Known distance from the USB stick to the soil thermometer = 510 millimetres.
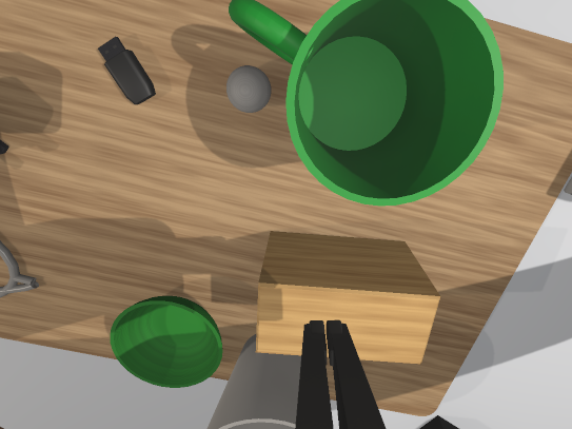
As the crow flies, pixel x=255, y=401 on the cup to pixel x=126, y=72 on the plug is 220 millimetres.
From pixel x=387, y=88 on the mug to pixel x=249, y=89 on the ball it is 87 millimetres.
